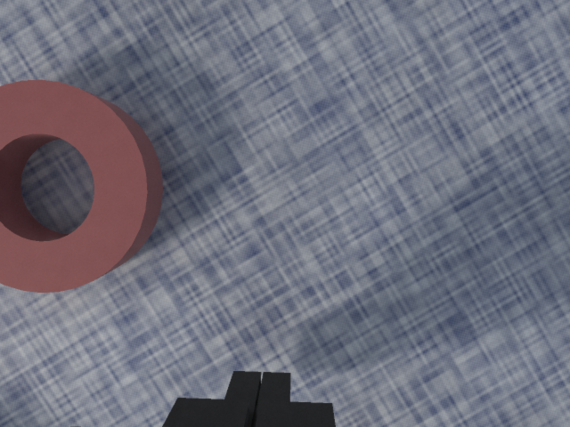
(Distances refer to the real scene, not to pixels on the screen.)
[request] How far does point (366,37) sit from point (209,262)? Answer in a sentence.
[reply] They're about 0.091 m apart.
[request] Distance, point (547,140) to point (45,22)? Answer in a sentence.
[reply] It's about 0.17 m.
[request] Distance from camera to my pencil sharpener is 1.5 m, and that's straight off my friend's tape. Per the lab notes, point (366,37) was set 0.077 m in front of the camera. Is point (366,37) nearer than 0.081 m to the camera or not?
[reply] Yep
